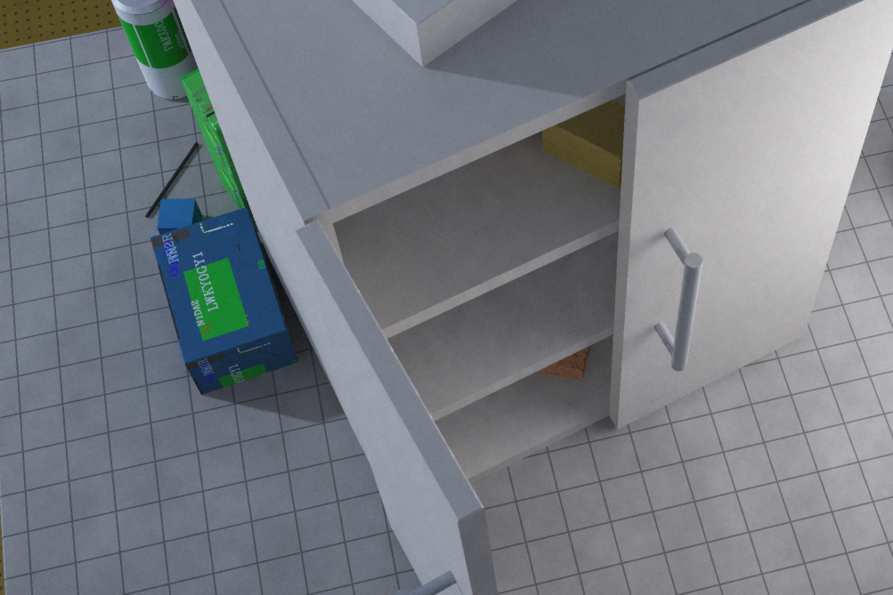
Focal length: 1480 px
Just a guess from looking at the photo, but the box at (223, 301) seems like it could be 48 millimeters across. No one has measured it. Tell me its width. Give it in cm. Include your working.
Depth ≈ 119.3 cm
Opposite edges: (171, 317), (273, 285)
Apparent size = √((273 - 171)² + (317 - 285)²) = 107 px
Physical size = depth × apparent size / focal length = 119.3 × 107 / 1480 = 8.6 cm
